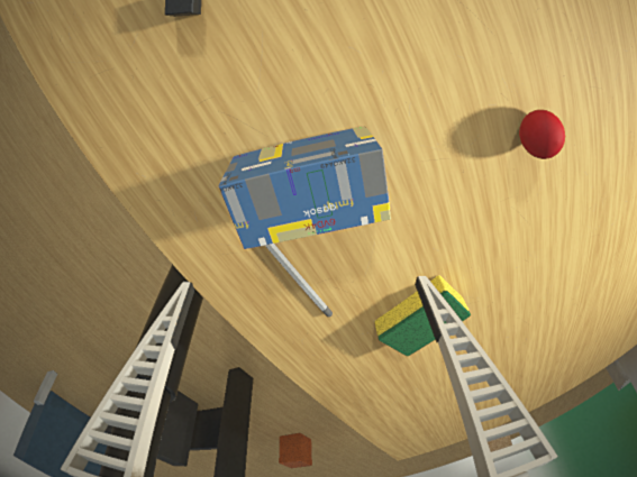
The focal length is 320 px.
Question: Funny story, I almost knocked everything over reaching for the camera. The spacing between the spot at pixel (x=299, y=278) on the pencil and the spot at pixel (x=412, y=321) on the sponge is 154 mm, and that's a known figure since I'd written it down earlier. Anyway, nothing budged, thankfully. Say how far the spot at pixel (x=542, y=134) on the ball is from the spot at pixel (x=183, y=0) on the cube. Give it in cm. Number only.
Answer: 33.2

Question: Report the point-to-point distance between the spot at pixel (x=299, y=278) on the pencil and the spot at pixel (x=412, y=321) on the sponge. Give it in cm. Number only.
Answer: 15.4

